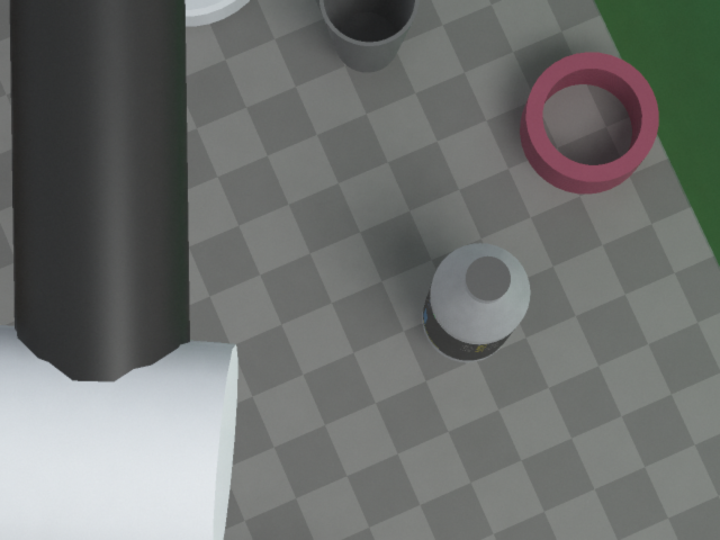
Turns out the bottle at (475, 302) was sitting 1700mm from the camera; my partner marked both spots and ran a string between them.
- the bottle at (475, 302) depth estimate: 1700mm
